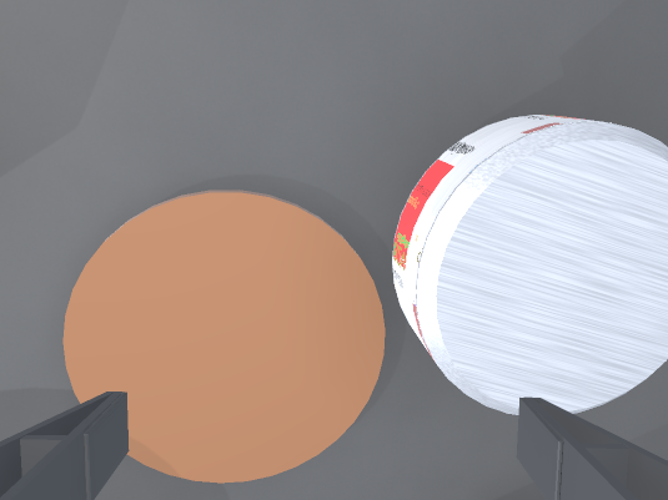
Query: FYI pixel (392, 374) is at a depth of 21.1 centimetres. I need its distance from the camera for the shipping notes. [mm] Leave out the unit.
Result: 211
